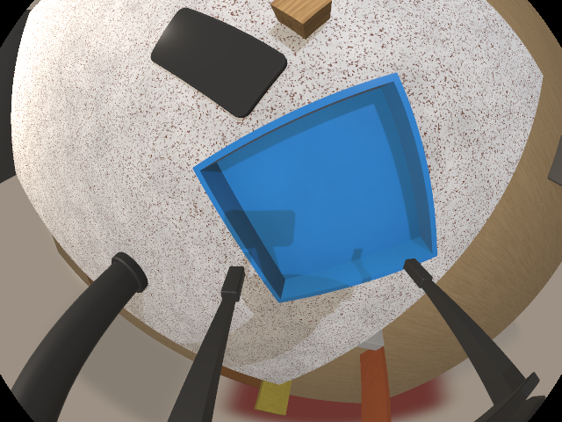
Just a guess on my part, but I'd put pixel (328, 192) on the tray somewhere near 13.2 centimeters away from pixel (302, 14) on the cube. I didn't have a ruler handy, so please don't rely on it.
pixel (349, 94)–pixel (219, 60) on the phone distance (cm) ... 11.7
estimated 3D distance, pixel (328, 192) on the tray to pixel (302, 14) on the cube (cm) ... 15.1
